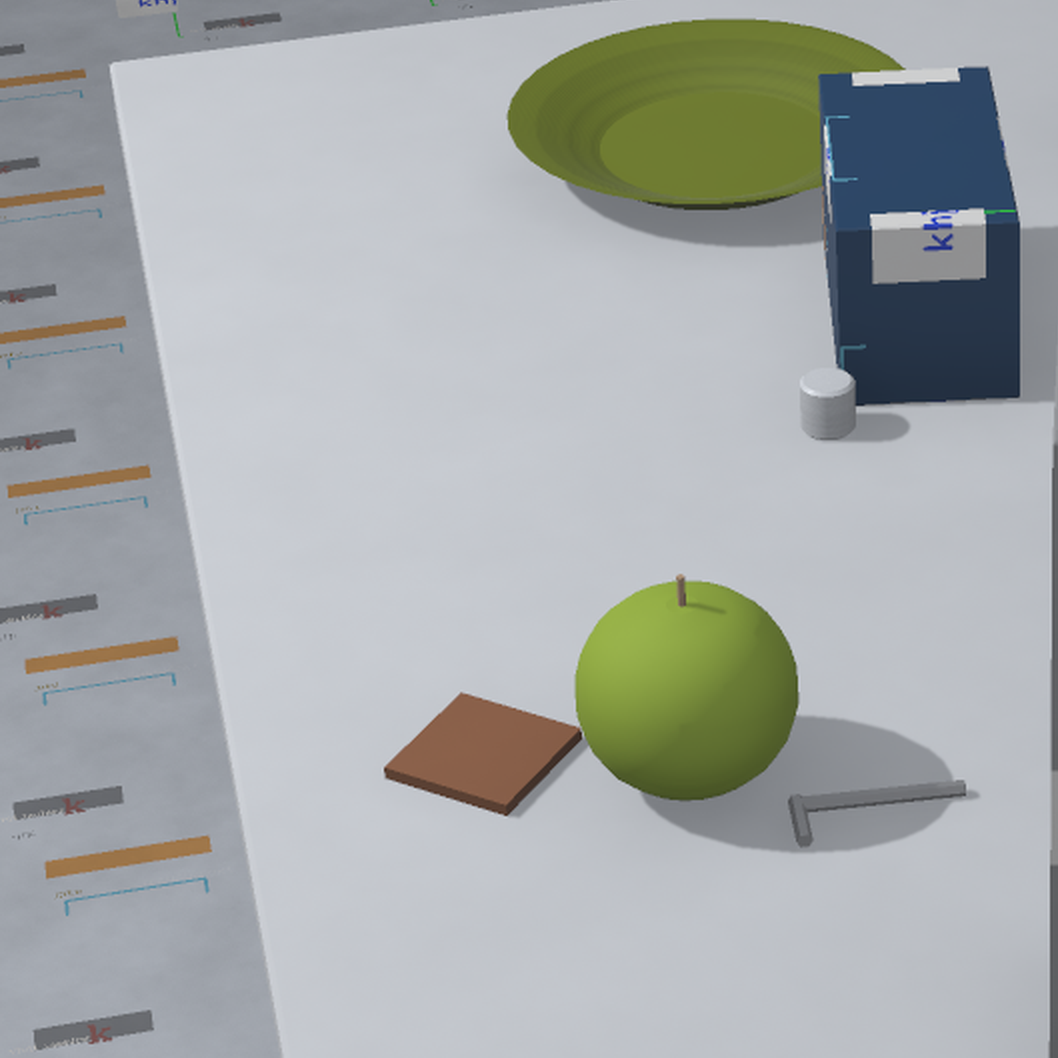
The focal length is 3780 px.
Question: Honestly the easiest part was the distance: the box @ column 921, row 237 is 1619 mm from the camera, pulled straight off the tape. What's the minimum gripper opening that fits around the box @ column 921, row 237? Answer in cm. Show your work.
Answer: Depth ≈ 161.9 cm (from the question)
Edges: (825, 240), (1019, 231)
Apparent size = √((1019 - 825)² + (240 - 231)²) = 194 px
Actual size = depth · apparent size / focal length = 161.9 · 194 / 3780 = 8.3 cm
